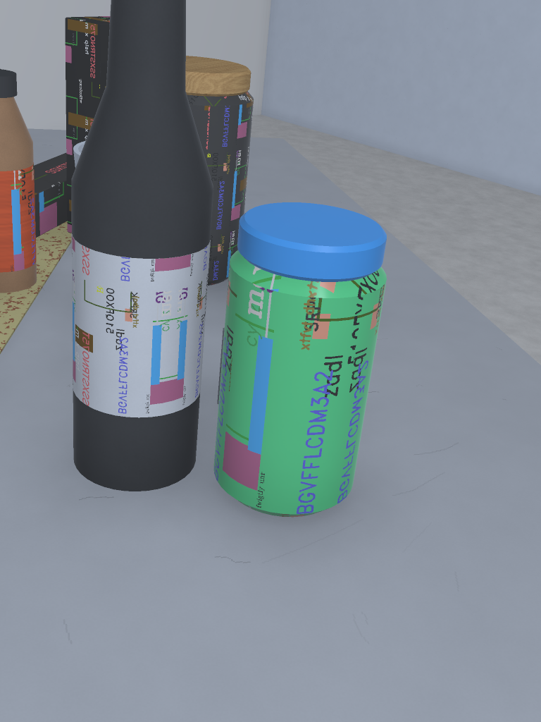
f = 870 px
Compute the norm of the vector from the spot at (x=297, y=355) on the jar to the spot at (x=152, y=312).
6.4 centimetres.
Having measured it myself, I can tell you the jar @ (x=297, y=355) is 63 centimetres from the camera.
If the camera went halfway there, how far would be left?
31.5 centimetres.
